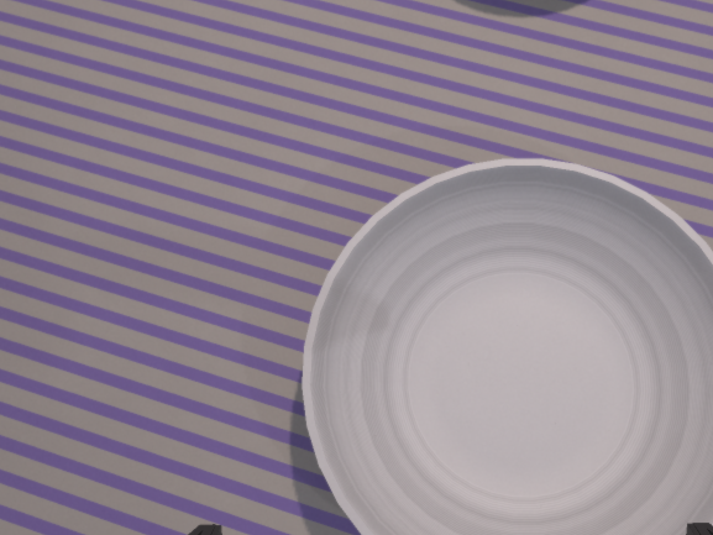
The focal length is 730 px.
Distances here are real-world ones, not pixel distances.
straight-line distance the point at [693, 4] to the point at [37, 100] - 307 millimetres
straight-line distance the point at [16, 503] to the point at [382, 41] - 249 millimetres
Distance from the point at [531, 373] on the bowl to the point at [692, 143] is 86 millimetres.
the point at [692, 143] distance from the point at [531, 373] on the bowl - 86 millimetres
